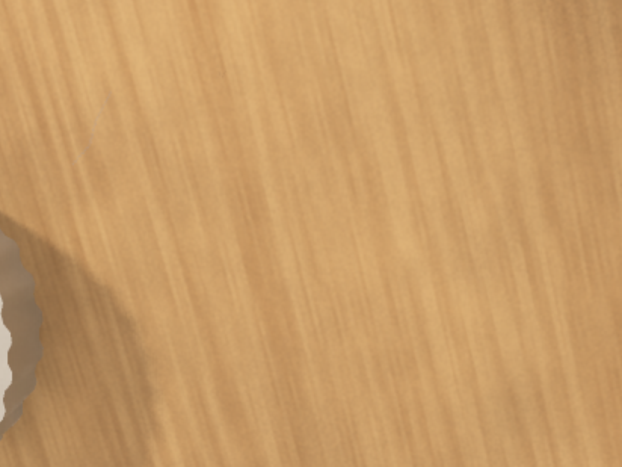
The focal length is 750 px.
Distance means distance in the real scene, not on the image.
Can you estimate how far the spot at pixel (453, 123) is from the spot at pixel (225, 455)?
6.8 cm.
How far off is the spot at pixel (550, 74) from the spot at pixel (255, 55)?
4.5 cm.
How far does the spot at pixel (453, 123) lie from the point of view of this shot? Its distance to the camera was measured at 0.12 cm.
I think there's been a mix-up: it looks like 12 cm, not 0.12 cm.
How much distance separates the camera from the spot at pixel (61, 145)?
12.1 cm.
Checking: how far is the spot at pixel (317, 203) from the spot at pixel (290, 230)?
0.6 cm.
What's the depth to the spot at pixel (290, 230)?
12.3 cm.
